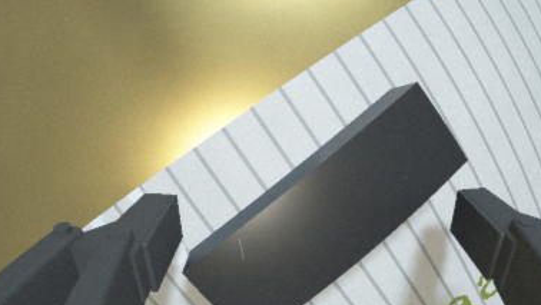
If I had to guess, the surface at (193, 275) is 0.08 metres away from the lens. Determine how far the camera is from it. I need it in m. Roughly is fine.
0.09 metres
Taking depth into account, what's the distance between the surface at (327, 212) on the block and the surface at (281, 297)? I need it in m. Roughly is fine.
0.03 metres
